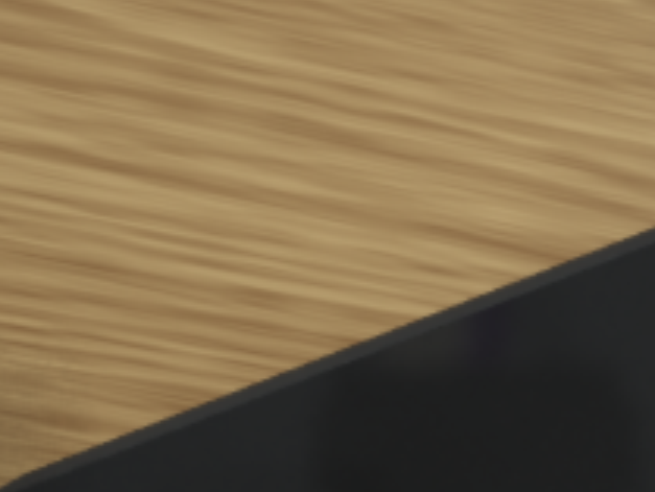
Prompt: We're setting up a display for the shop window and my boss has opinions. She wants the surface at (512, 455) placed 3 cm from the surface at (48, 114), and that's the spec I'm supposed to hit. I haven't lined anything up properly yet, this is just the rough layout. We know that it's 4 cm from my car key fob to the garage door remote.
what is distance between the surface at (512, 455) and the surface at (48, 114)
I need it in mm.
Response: 102 mm

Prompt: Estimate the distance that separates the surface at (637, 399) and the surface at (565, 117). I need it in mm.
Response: 52 mm

